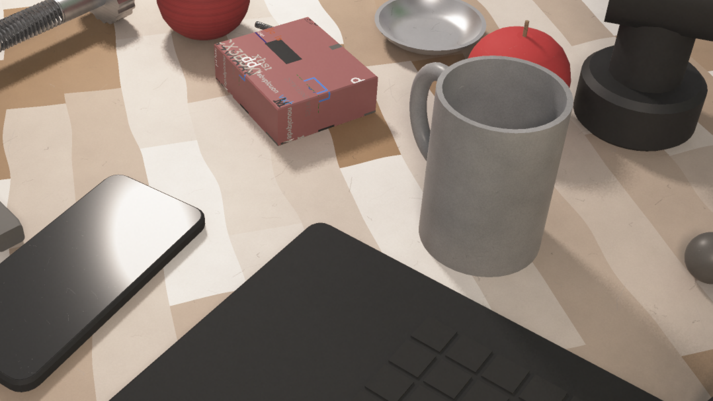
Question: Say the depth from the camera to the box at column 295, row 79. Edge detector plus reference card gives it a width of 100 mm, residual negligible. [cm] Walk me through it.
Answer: Actual span ≈ 10.0 cm (as stated)
Edge pixels: (235, 99), (354, 57)
Apparent span = √((354 − 235)² + (99 − 57)²) = 126 px
Focal length ≈ 970 px
Depth = focal length × actual span ÷ apparent span = 970 × 10.0 ÷ 126 = 77.0 cm
